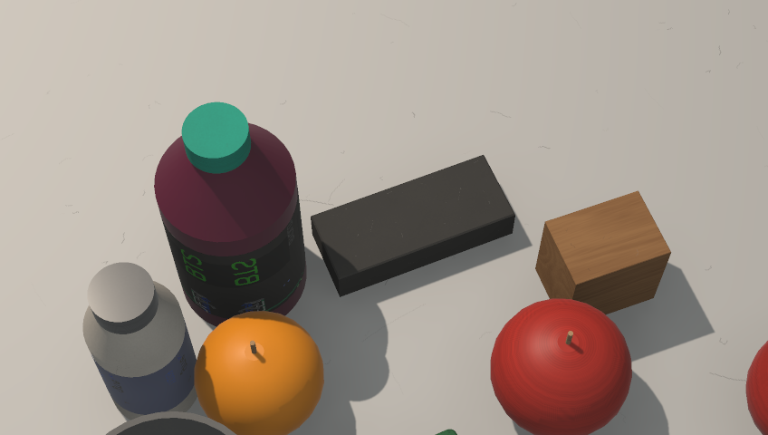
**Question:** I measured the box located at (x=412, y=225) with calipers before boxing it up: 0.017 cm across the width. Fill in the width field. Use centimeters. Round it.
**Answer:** 0.017 cm can't be right. It looks like about 5 cm.

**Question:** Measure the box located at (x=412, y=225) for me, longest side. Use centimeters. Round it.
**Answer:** 10 cm.

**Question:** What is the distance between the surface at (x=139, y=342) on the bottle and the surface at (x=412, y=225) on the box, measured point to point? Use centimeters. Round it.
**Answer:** 17 cm.

